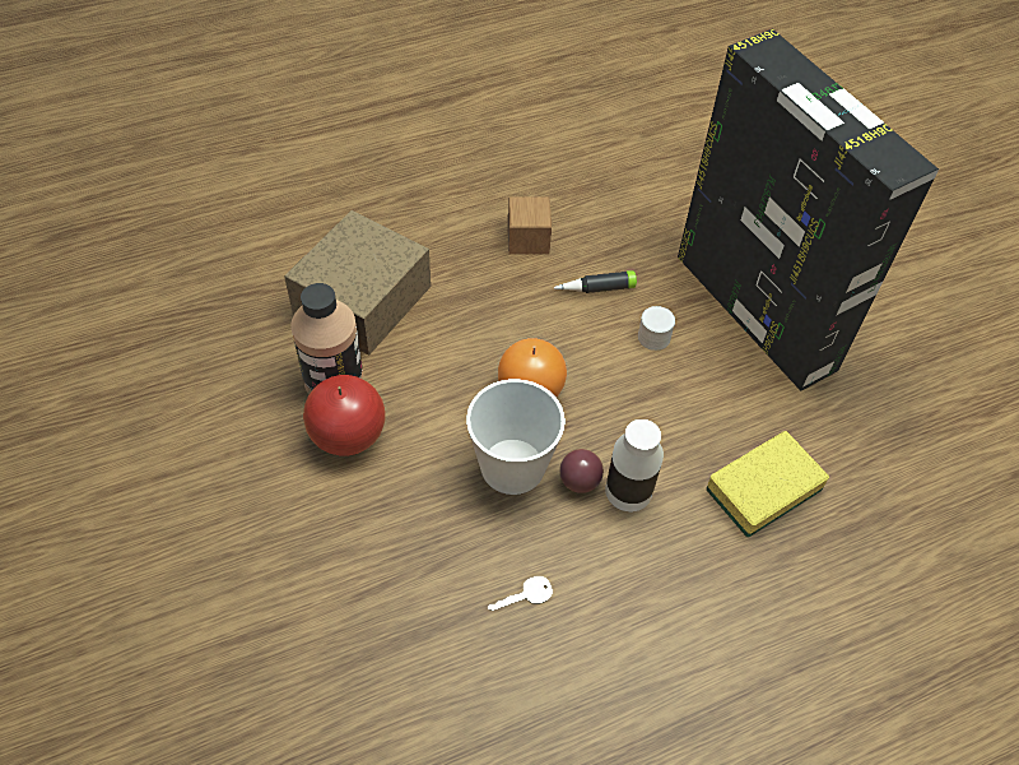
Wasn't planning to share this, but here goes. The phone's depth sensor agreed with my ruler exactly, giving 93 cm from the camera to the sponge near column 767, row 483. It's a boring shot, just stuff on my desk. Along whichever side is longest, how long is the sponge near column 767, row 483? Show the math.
Distance ≈ 93.0 cm (given)
Edges: (723, 510), (809, 455)
Apparent size = sqrt((809 - 723)^2 + (510 - 455)^2) = 102 px
Focal length ≈ 1020 px
Actual size = distance * apparent size / focal length = 93.0 * 102 / 1020 = 9.3 cm
